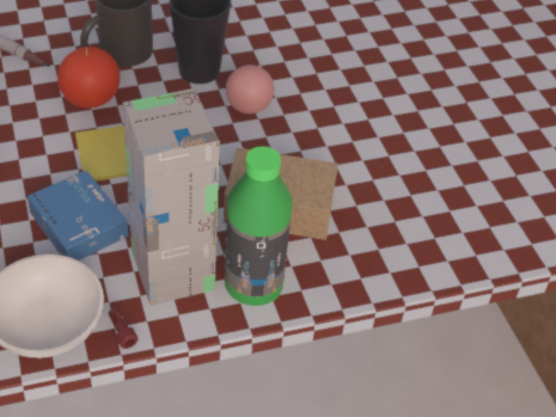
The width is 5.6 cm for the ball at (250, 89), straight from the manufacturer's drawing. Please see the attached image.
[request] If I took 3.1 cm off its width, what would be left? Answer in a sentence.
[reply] That would be 2.5 cm.
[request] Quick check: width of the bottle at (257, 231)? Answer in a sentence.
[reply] Width-wise, the bottle at (257, 231) comes in at 5.5 cm.
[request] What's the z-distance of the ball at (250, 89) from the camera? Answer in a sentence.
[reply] Seen from the camera, the ball at (250, 89) lies at a depth of 110.2 cm.
